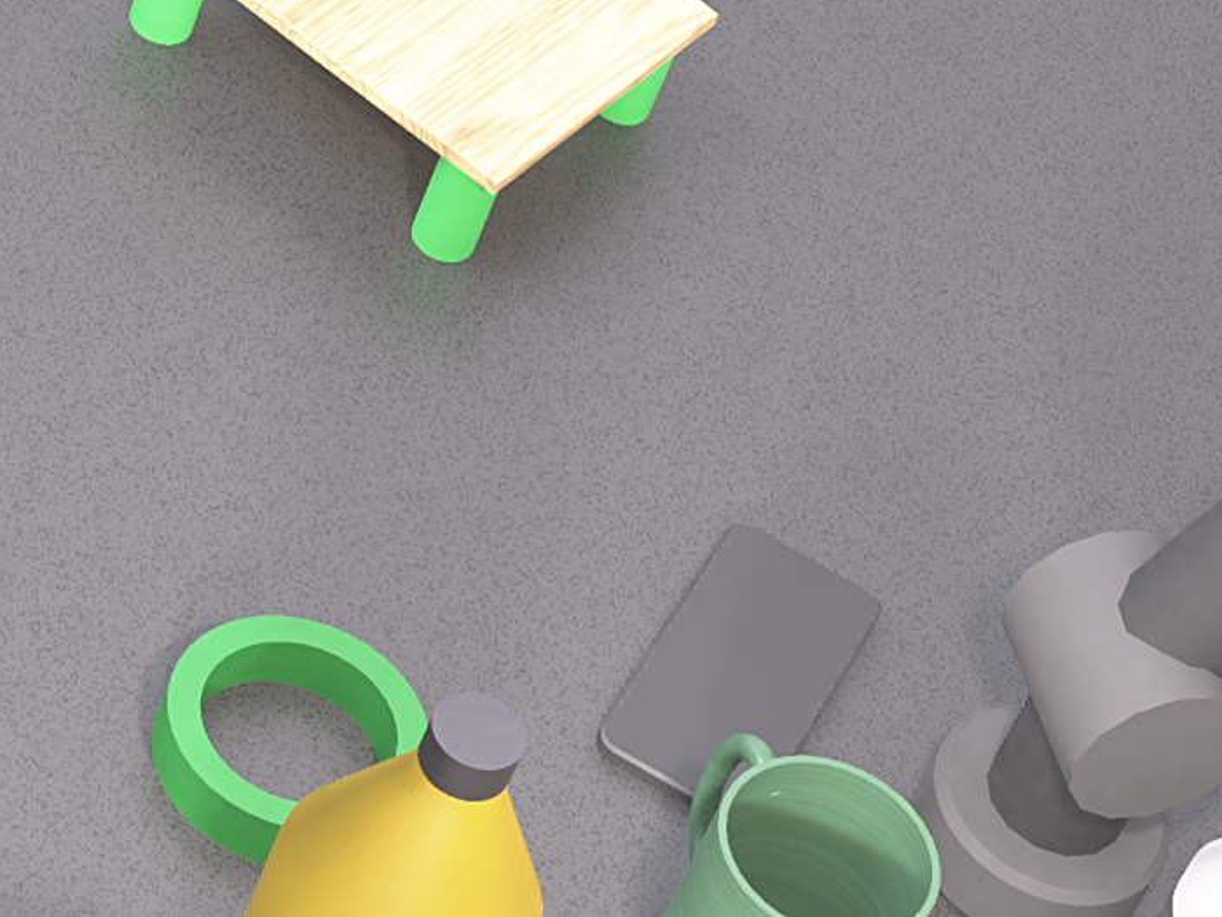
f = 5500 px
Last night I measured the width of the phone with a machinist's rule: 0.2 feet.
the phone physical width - 0.2 feet.
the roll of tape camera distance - 6 feet.
